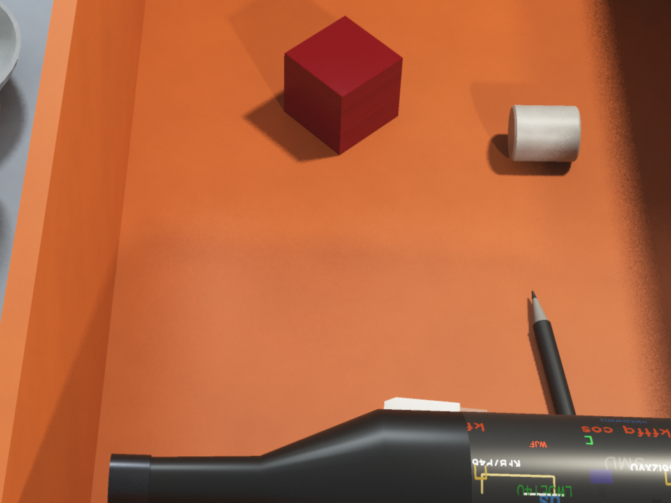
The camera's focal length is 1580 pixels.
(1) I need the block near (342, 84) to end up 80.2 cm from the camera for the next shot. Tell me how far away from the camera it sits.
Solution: approximately 94.6 cm
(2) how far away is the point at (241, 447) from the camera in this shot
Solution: approximately 84.2 cm
